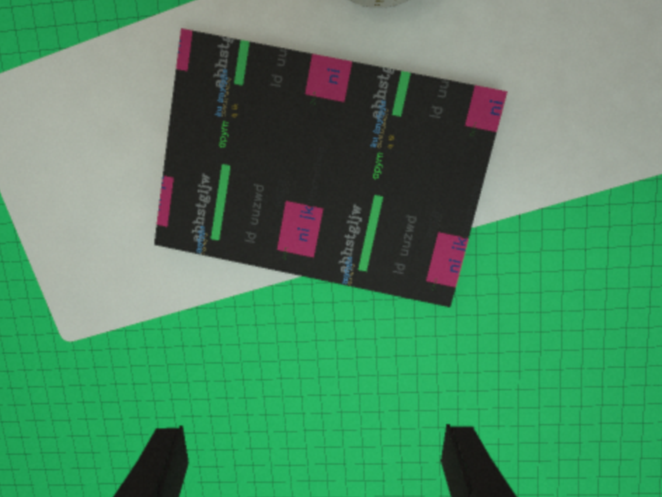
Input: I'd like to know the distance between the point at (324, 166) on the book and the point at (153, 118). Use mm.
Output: 131
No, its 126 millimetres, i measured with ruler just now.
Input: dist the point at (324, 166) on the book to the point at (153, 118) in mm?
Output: 126
